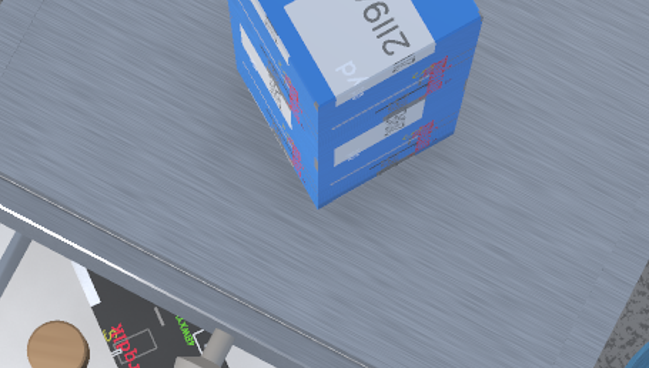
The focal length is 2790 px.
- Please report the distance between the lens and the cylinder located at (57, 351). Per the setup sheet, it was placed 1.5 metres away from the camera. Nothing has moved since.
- 1.5 metres.
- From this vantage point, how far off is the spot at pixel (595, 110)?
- Roughly 1.351 metres.
